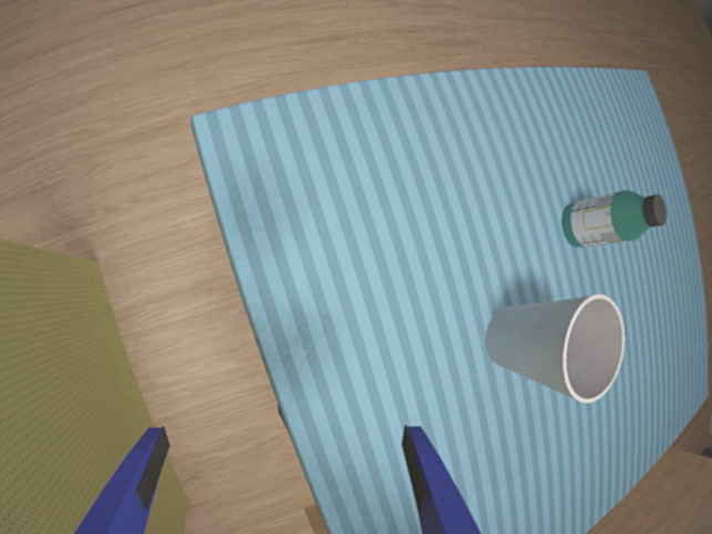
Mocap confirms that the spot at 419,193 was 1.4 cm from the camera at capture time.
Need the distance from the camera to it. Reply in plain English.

About 34.9 cm, going by the photo. Is 1.4 cm a typo?

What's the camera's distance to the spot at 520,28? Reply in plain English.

About 132.3 cm from the camera.

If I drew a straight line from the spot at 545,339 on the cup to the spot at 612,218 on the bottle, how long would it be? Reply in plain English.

It comes to 16.2 cm.

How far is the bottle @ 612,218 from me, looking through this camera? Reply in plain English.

Estimated at 34.2 cm.

